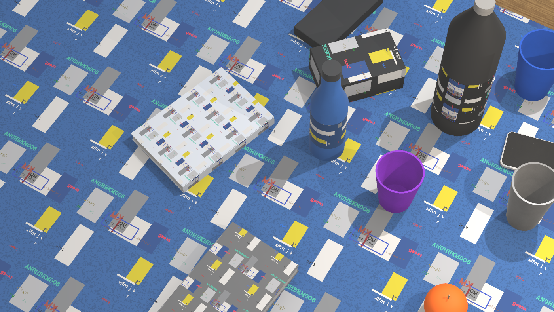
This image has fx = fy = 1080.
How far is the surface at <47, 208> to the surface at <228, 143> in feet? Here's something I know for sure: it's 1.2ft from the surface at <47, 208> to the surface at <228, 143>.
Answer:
1.2ft
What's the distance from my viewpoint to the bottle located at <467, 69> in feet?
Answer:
6.3ft
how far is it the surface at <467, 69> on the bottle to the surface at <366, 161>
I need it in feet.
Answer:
1ft
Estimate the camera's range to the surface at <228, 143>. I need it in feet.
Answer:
6.9ft
